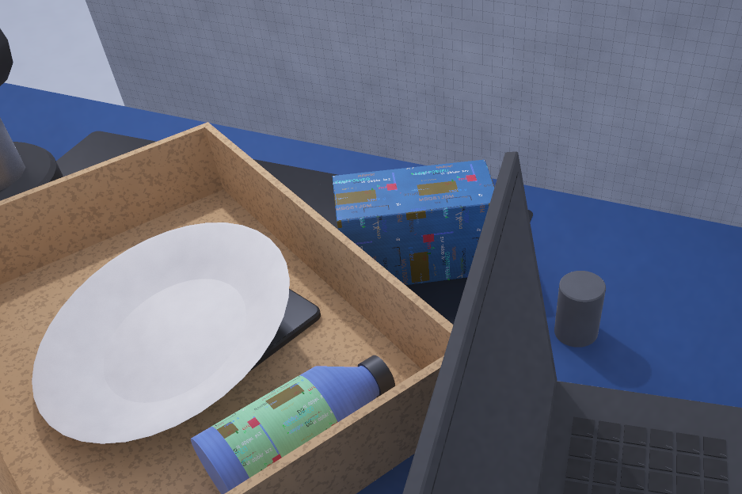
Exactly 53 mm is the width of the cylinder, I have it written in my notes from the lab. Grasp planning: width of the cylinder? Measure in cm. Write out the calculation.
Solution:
Real size = 5.3 cm (your figure)
So the width is 5.3 cm.
